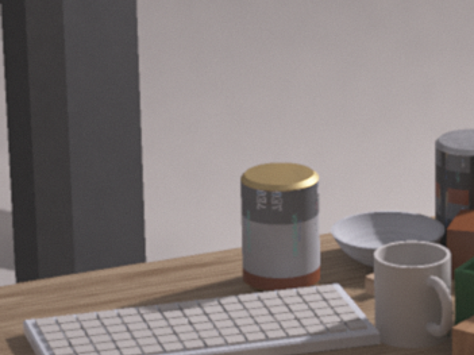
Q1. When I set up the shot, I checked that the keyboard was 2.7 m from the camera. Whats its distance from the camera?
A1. Depth: 2.7 m.

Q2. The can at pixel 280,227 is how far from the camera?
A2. The camera is 2.81 m from the can at pixel 280,227.

